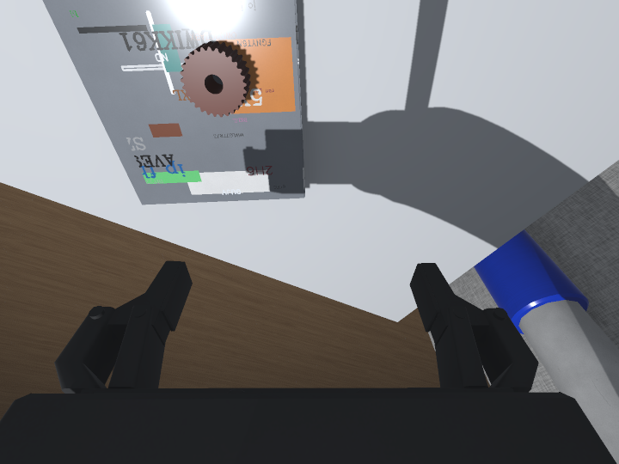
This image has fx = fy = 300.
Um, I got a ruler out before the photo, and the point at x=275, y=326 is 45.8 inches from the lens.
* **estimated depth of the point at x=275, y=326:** 45.8 inches
